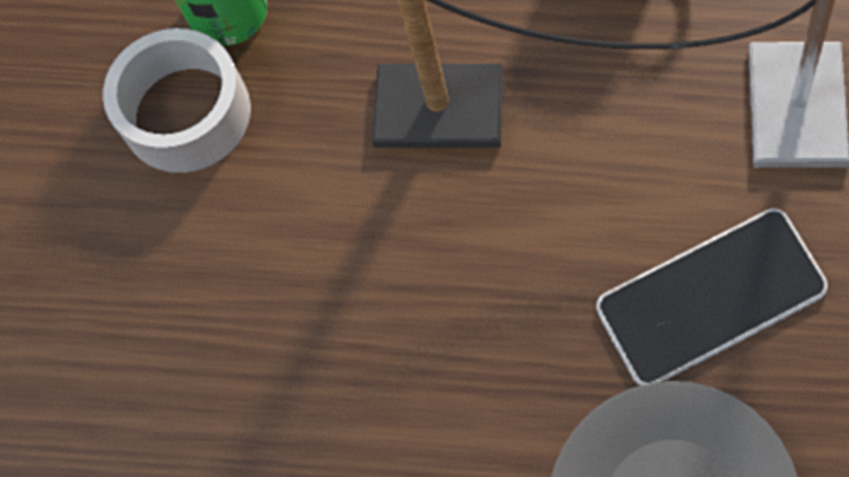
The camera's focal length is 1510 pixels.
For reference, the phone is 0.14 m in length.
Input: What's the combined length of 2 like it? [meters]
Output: 0.28 m.
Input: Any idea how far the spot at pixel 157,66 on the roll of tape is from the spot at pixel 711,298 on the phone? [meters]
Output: 0.408 m.
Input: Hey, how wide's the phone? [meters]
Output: 0.067 m.
